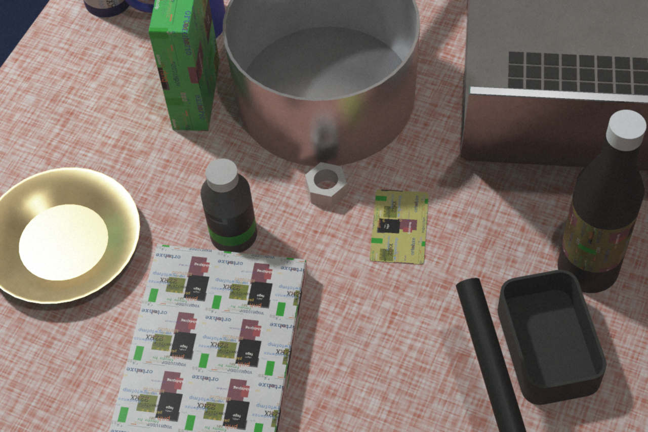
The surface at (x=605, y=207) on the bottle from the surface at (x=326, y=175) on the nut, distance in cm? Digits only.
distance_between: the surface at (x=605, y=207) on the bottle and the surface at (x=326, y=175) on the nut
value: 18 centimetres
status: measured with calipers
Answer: 18
